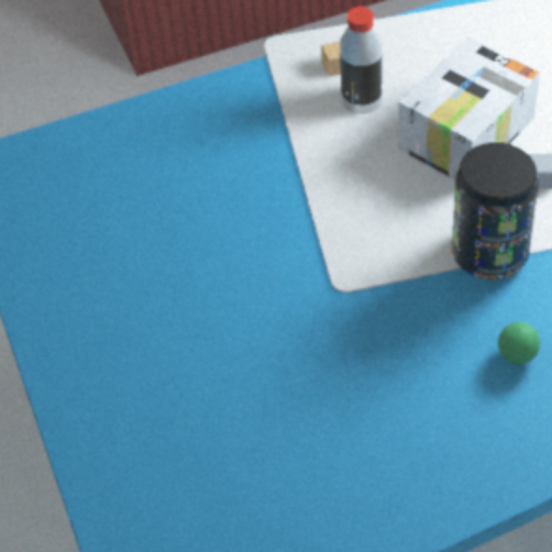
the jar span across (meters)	0.08
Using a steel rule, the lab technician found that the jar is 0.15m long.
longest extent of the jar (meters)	0.15
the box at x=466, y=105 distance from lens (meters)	1.44
